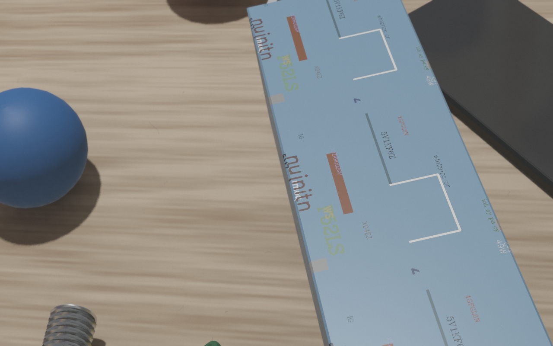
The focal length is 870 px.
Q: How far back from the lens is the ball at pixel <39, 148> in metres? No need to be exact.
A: 0.38 metres or so.
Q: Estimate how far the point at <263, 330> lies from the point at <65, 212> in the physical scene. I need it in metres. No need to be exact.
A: Estimated: 0.12 metres.
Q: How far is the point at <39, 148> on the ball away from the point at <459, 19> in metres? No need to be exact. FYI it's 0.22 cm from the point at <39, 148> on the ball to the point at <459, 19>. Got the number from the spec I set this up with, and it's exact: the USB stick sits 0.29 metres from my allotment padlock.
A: Roughly 0.22 metres. The 0.22 cm figure must have the wrong number or unit.
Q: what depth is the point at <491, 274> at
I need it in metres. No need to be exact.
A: Depth: 0.28 metres.
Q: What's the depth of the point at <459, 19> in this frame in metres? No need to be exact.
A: Roughly 0.46 metres from the viewpoint.
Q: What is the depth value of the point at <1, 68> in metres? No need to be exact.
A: The depth is 0.49 metres.
